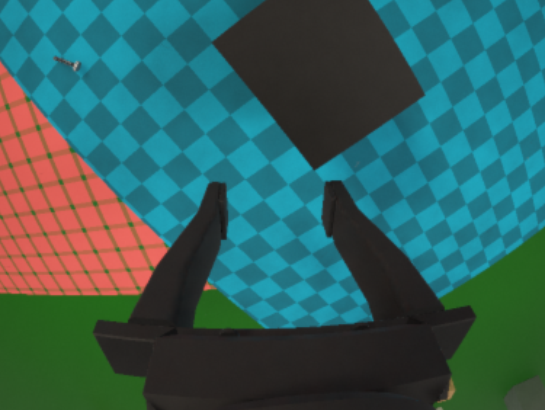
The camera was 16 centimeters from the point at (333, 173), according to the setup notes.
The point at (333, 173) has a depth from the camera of 16 centimeters.
